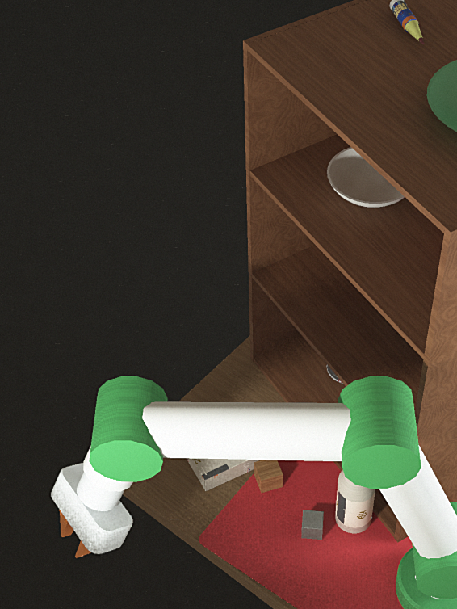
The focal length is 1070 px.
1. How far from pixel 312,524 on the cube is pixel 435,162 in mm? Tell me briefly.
Just about 568 mm.
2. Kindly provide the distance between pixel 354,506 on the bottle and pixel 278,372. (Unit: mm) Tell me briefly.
Roughly 295 mm.
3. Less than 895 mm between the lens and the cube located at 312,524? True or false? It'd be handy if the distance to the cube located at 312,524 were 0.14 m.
false
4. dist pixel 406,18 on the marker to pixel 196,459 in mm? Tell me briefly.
That's roughly 662 mm.
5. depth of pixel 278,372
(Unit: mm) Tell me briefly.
Maybe 1628 mm.
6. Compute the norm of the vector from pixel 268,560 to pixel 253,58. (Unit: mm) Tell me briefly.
Looks like 655 mm.
